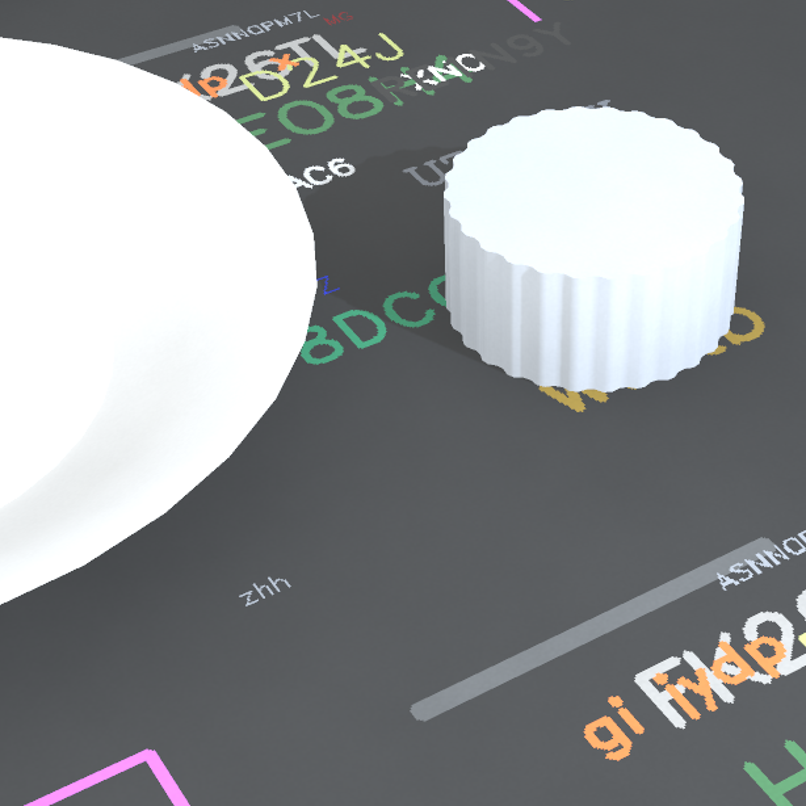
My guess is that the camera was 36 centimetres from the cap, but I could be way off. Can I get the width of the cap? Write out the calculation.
Distance from the camera ~ 38.1 cm
Edge pixels: (445, 249), (738, 249)
Span in the image = 738 - 445 = 293 px
Focal length ~ 1980 px
True span = distance from the camera * span in the image / focal length = 38.1 * 293 / 1980 = 5.6 cm
